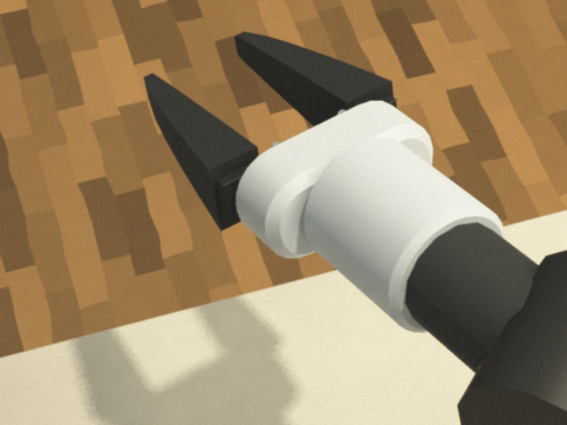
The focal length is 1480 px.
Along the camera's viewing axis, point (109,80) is 184.5 cm out.
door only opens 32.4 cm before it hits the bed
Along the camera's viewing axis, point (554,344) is 50.4 cm out.
